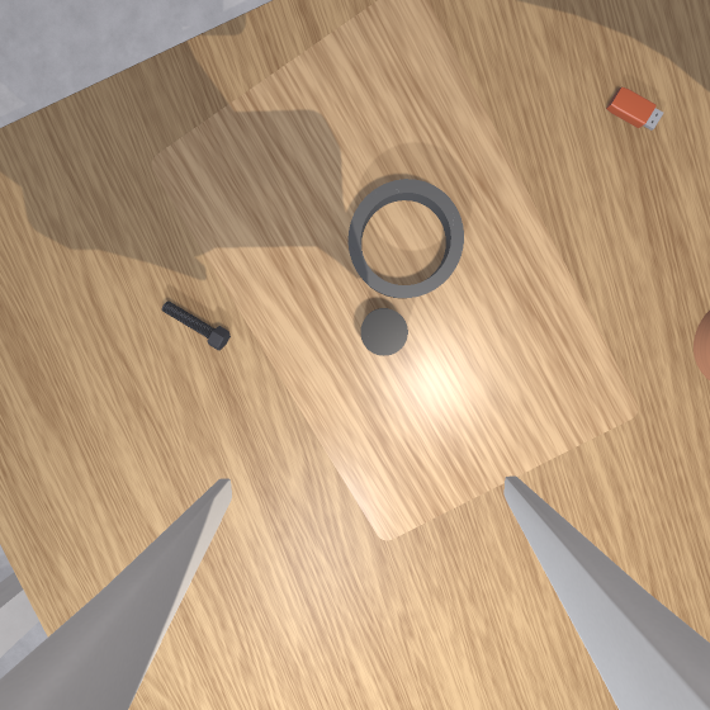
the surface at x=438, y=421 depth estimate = 361 millimetres
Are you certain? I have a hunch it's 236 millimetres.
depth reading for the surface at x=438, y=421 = 361 millimetres
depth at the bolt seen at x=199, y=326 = 347 millimetres
